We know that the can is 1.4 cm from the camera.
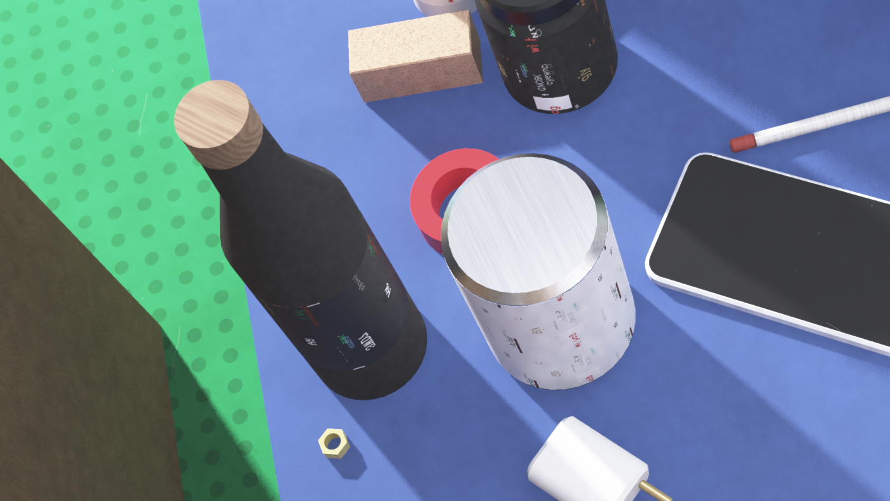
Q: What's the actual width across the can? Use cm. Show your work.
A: 1.4 cm can't be right, so I'll go by the picture.
Depth ~ 71.8 cm
Edge pixels: (470, 309), (613, 234)
Size in the image = sqrt((613 - 470)**2 + (309 - 234)**2) = 161 px
Focal length ~ 1640 px
True size = depth * size in the image / focal length = 71.8 * 161 / 1640 = 7.0 cm
